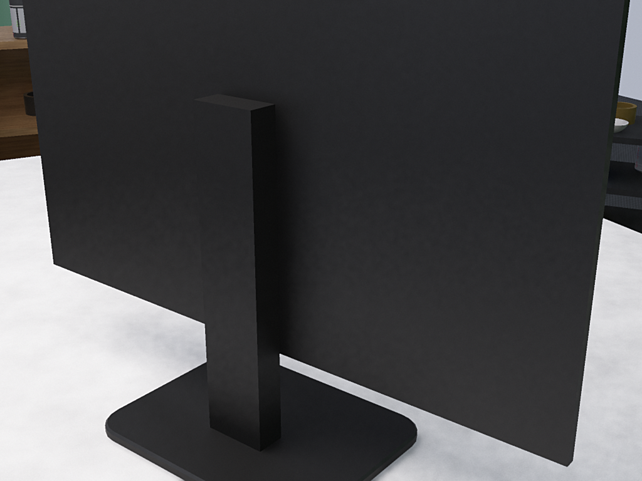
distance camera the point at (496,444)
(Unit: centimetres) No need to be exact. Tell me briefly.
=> The distance between the lens and the point at (496,444) is 71 cm.
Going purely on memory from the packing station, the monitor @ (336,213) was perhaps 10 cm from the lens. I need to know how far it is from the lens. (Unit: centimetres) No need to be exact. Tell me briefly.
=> The monitor @ (336,213) has a depth from the camera of 60 cm.
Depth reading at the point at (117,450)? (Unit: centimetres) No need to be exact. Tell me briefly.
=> The range from the camera to the point at (117,450) is 70 cm.
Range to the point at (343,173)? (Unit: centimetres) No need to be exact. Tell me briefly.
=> The z-distance from the camera to the point at (343,173) is 59 cm.
